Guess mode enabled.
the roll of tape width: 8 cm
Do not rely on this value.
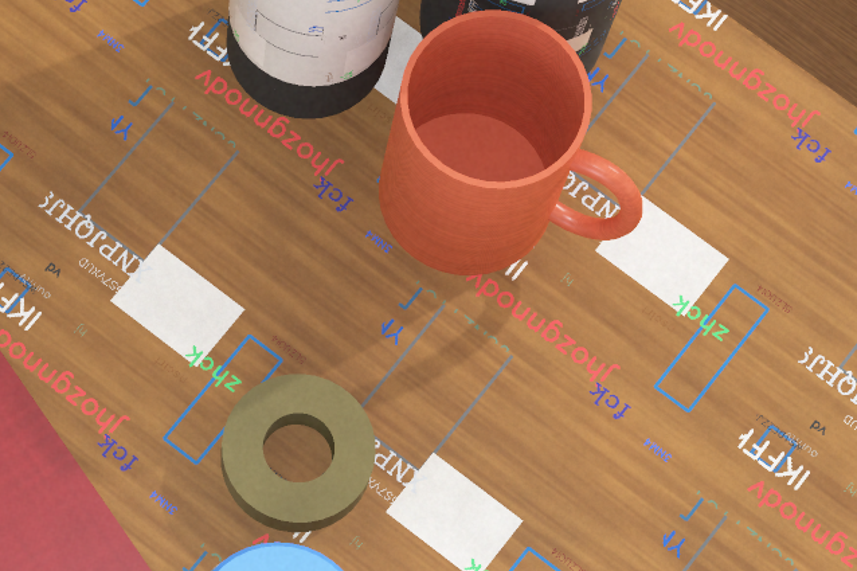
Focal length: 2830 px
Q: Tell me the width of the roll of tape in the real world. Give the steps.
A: Distance from the camera ≈ 125.2 cm
Opposite edges: (225, 429), (369, 477)
Apparent size = √((369 - 225)² + (477 - 429)²) = 152 px
Real size = distance from the camera · apparent size / focal length = 125.2 · 152 / 2830 = 6.7 cm
